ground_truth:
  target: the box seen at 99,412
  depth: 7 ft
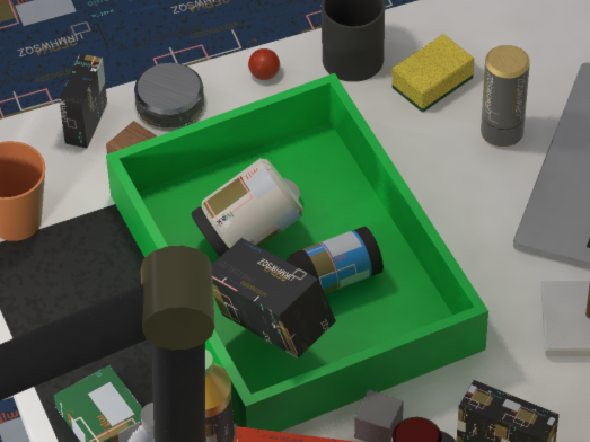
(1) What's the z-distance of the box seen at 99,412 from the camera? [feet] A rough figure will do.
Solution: 7 ft
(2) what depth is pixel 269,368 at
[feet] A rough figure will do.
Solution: 7 ft
